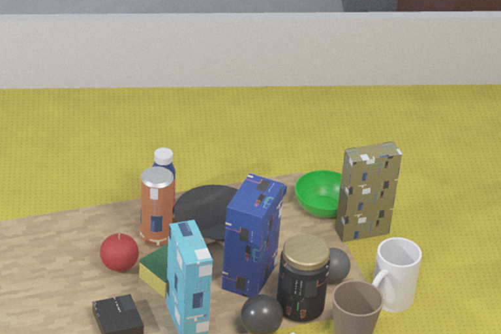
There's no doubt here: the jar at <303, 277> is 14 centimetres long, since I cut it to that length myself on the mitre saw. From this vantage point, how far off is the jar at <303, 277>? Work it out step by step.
True size: about 14.0 cm, as given
Endpoints: (299, 321), (307, 234)
Size in pixels = sqrt((307 - 299)^2 + (321 - 234)^2) = 87 px
Focal length: about 1490 px
Distance = focal length * true size / size in pixels = 1490 * 14.0 / 87 = 239.8 cm
